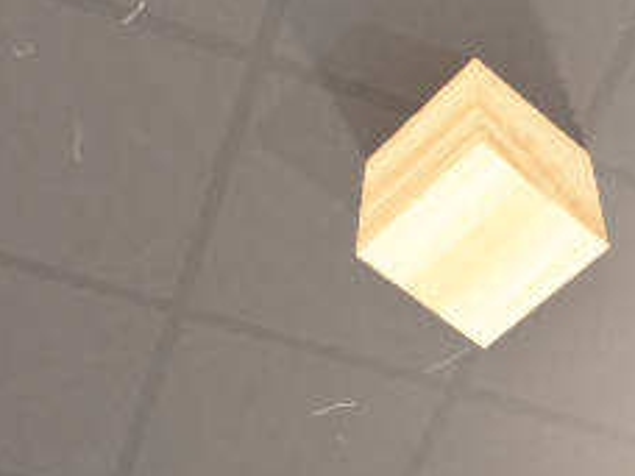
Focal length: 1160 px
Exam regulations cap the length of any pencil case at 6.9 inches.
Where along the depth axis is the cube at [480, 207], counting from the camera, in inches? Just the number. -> 6.8
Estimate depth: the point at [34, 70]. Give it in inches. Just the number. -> 7.8
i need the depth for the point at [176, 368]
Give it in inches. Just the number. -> 9.2
